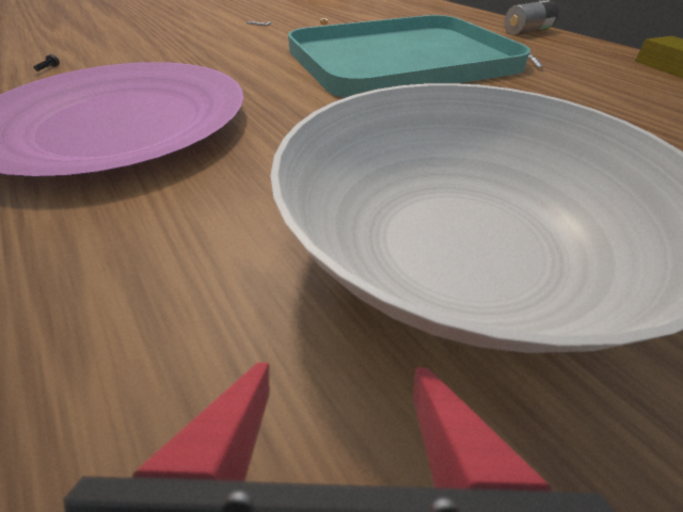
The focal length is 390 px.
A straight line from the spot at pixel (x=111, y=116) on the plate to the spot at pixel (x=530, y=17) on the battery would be 48.8 centimetres long.
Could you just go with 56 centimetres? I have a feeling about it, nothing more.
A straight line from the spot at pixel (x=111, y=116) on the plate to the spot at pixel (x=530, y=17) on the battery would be 48.8 centimetres long.
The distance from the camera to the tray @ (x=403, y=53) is 43.3 centimetres.
